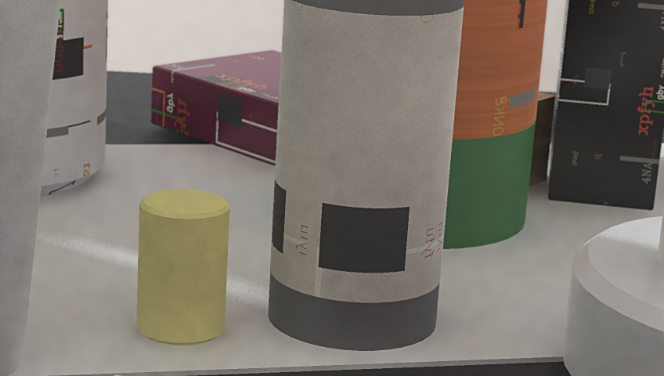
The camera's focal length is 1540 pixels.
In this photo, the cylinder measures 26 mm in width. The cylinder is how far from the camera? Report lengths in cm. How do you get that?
Physical span ≈ 2.6 cm (as stated)
Edge pixels: (137, 265), (227, 269)
Span in the image = √((227 - 137)² + (269 - 265)²) = 90 px
Depth = focal length × physical span / span in the image = 1540 × 2.6 / 90 = 44.5 cm
